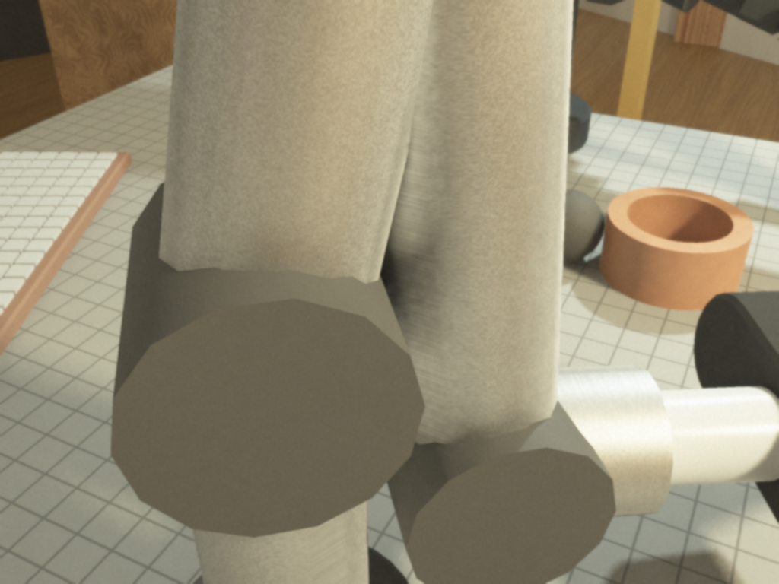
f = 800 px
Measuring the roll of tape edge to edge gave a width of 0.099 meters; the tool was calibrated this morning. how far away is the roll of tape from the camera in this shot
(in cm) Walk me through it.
True size ≈ 9.9 cm, as given
Endpoints: (603, 236), (745, 260)
Size in pixels = √((745 - 603)² + (260 - 236)²) = 144 px
Distance from the camera = focal length × true size / size in pixels = 800 × 9.9 / 144 = 55.0 cm
